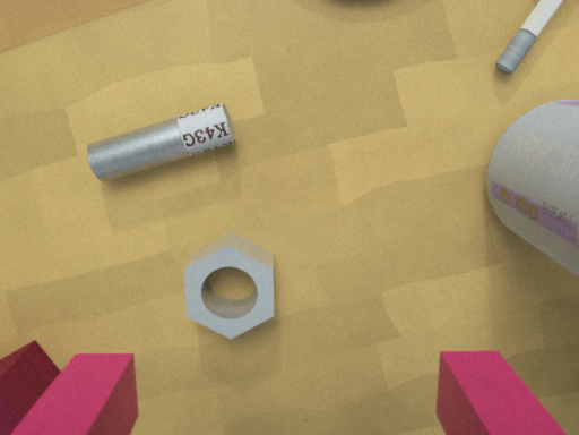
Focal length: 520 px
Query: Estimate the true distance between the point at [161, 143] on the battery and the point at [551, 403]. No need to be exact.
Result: roughly 19 cm
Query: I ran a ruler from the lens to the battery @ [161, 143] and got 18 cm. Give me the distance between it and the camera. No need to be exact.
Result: The depth is 18 cm.
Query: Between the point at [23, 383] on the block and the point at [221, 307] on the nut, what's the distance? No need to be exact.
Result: It comes to 8 cm.
